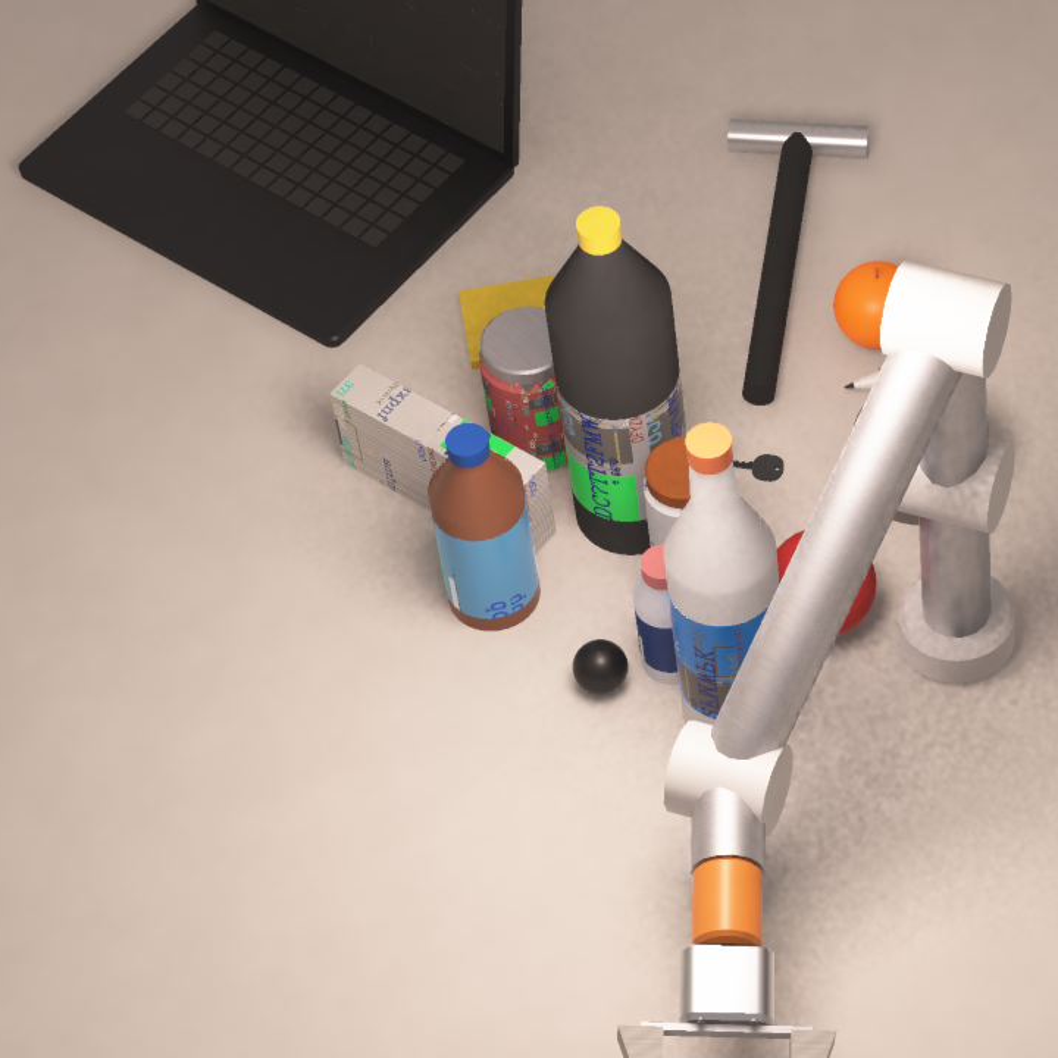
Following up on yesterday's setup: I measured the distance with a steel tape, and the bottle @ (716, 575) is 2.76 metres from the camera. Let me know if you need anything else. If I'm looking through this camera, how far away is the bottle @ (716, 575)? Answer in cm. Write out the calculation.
Depth: about 276.0 cm (your figure)
No estimate is needed, so the answer is 276.0 cm.
